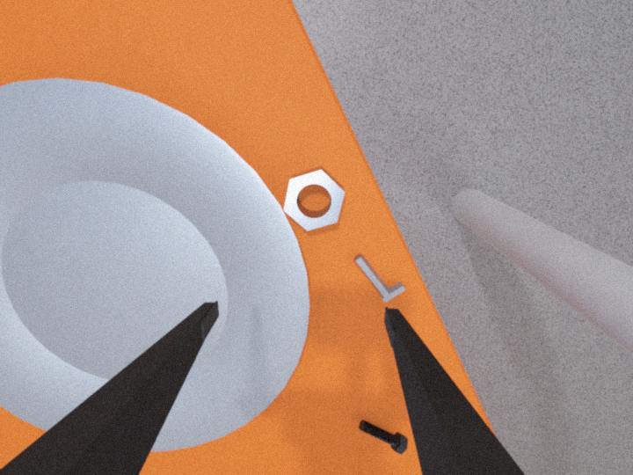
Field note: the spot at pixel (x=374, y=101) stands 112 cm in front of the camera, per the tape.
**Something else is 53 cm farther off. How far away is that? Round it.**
165 cm

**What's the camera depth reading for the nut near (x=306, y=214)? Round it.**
27 cm

